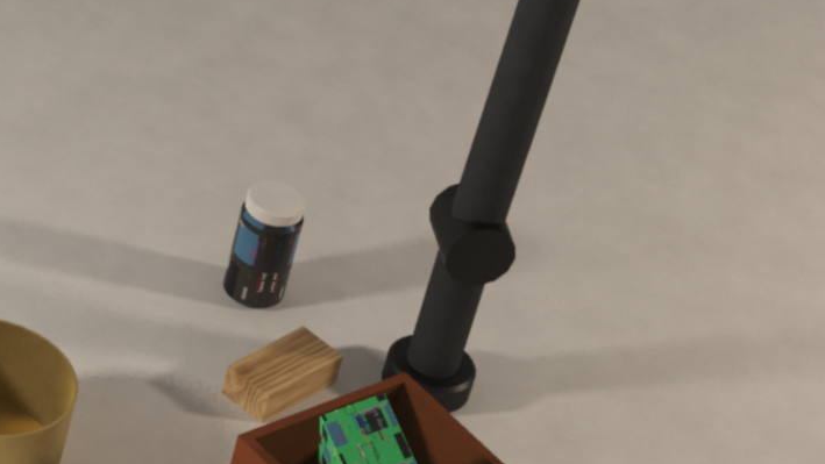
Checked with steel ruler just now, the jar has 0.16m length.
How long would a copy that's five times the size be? 0.8m
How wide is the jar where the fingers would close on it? 0.08m
